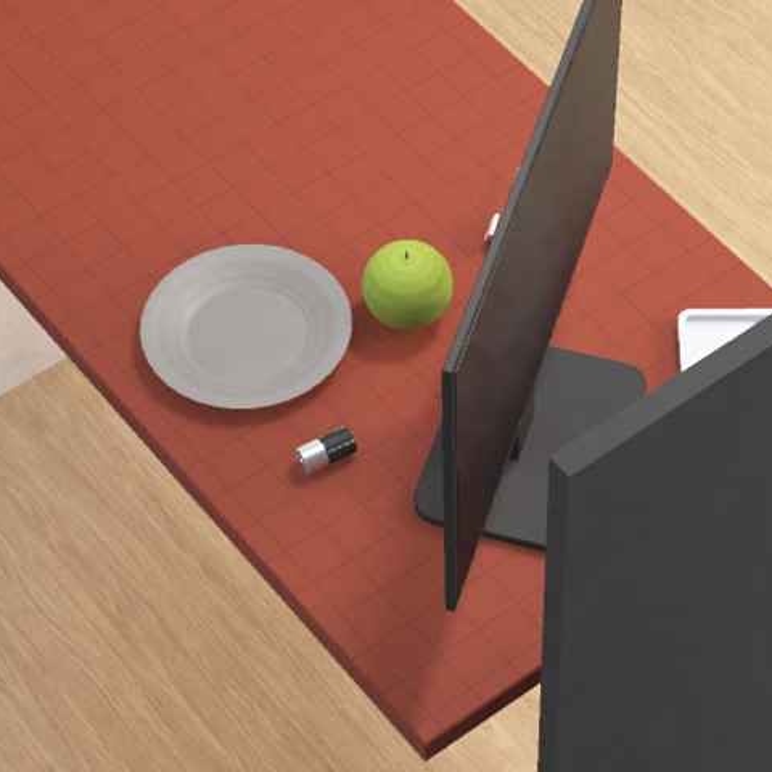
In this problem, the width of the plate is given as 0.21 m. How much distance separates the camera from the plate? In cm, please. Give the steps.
Actual size = 21.0 cm (from the question)
Edges: (140, 326), (351, 326)
Size in pixels = 351 − 140 = 211 px
Focal length ≈ 2650 px
Depth = focal length × actual size / size in pixels = 2650 × 21.0 / 211 = 263.7 cm
